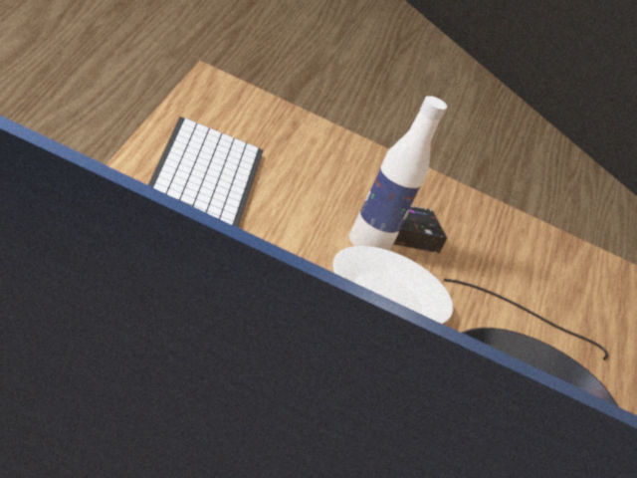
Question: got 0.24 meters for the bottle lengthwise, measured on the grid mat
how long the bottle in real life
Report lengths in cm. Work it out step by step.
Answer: Actual size = 24.0 cm, as given
So the length is 24.0 cm.
